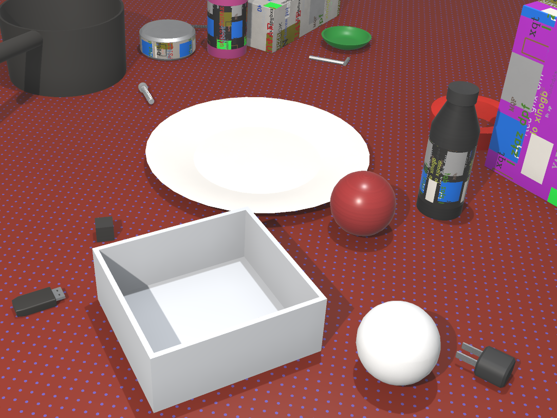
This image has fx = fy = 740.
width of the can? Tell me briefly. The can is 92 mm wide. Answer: The width of the can is 92 mm.
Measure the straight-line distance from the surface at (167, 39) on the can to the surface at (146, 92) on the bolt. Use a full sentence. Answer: As the crow flies, the surface at (167, 39) on the can to the surface at (146, 92) on the bolt is 144 mm.
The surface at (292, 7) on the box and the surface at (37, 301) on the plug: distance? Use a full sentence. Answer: A string stretched from the surface at (292, 7) on the box to the surface at (37, 301) on the plug would measure 744 mm.
